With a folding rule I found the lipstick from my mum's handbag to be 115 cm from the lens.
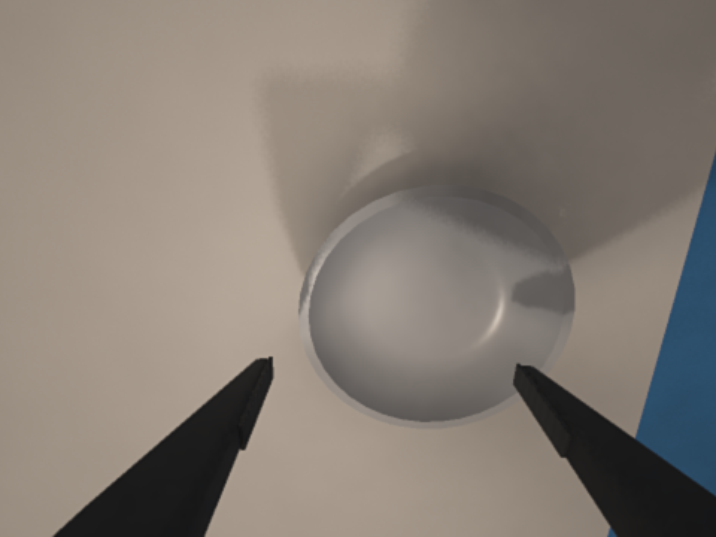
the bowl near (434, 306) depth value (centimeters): 12
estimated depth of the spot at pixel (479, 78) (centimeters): 10
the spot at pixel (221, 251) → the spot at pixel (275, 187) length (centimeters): 3
